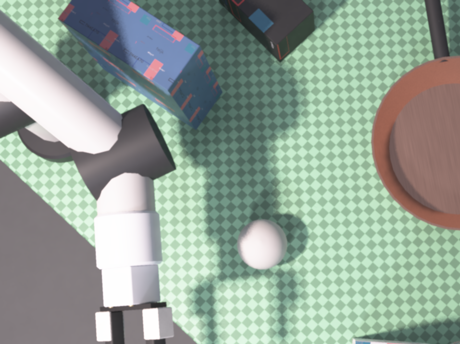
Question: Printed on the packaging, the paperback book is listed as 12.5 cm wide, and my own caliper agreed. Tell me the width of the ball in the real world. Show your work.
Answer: Depth ≈ 109.9 cm
Edges: (244, 261), (280, 226)
Size in the image = √((280 - 244)² + (261 - 226)²) = 50 px
Focal length ≈ 840 px
Actual size = depth · size in the image / focal length = 109.9 · 50 / 840 = 6.5 cm
